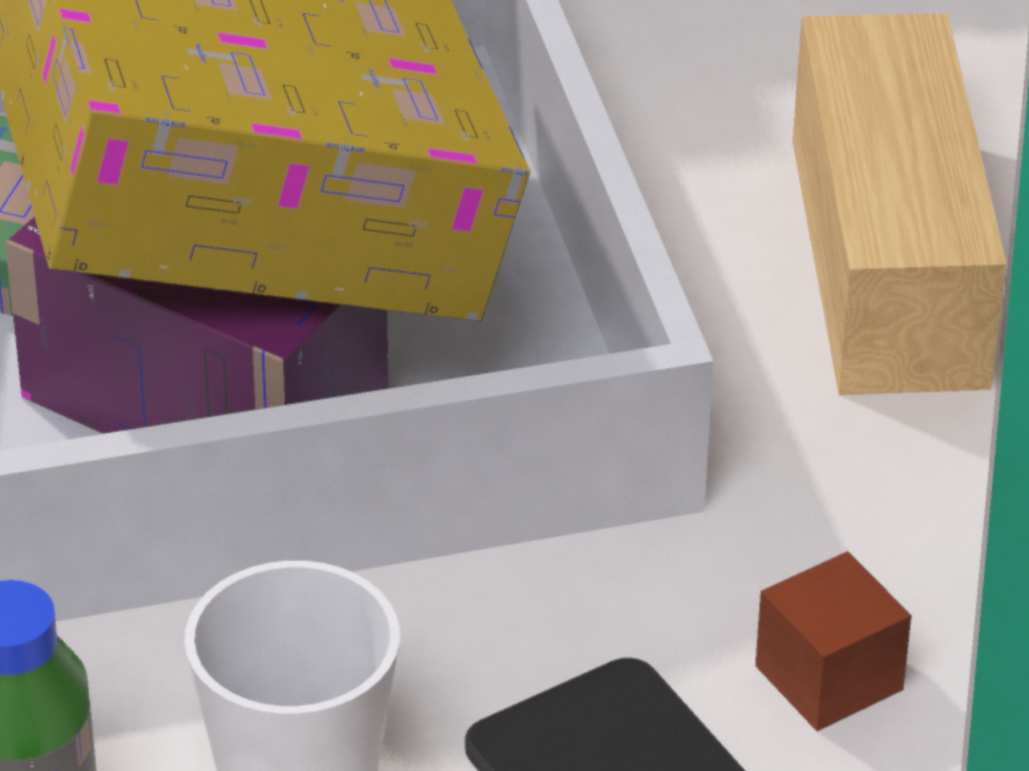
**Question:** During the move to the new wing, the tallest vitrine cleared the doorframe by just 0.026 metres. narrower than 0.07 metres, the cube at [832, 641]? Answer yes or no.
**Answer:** Yes

